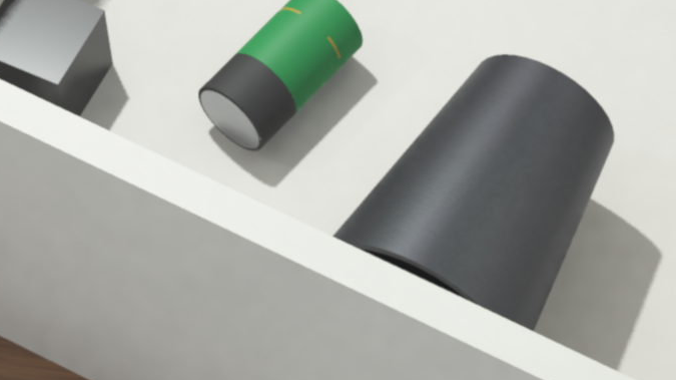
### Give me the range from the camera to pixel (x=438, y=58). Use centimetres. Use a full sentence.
The depth of pixel (x=438, y=58) is 128.4 centimeters.

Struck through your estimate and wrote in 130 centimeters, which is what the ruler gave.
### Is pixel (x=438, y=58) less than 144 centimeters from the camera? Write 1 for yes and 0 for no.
1

